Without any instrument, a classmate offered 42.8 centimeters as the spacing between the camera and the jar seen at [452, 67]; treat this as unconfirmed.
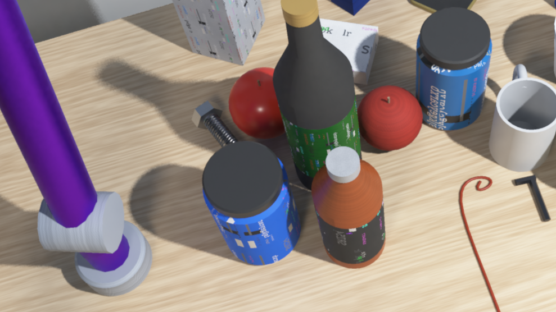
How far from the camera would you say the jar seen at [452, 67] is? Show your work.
True size ≈ 7.4 cm
Edge pixels: (416, 68), (489, 69)
Size in the image = √((489 − 416)² + (69 − 68)²) = 73 px
Focal length ≈ 820 px
Depth = focal length × true size ÷ size in the image = 820 × 7.4 ÷ 73 = 83.1 cm
